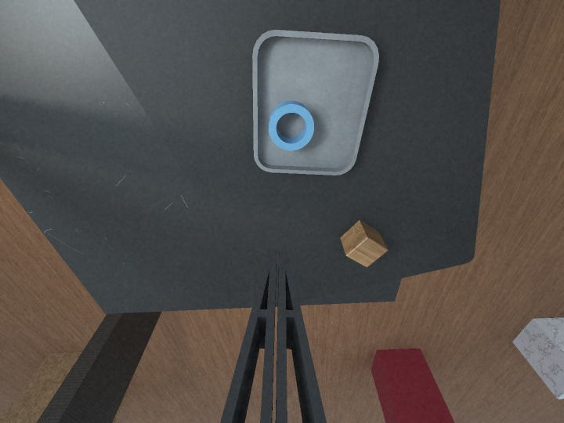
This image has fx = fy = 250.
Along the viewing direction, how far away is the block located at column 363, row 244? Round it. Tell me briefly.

Looks like 32 centimeters.

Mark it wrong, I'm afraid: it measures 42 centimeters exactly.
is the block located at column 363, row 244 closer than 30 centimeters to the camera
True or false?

false

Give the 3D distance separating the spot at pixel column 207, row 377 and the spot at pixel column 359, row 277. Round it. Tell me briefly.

328 centimeters

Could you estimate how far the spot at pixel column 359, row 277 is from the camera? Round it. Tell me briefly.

54 centimeters.

